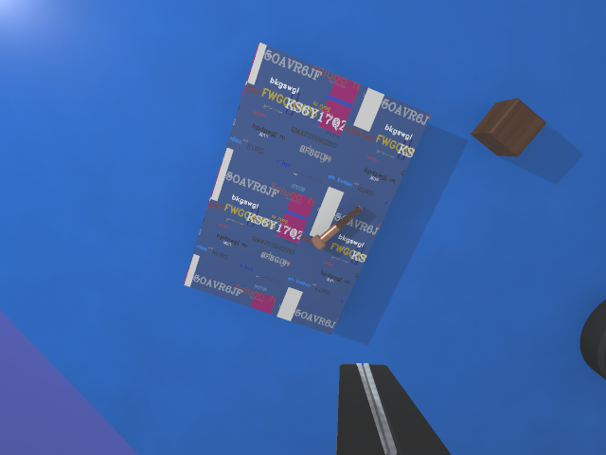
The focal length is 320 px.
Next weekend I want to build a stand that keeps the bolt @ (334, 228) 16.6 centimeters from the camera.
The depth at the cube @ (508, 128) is 20.9 centimeters.
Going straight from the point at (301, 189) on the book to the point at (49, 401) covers 164 centimeters.
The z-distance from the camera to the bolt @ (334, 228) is 22.3 centimeters.
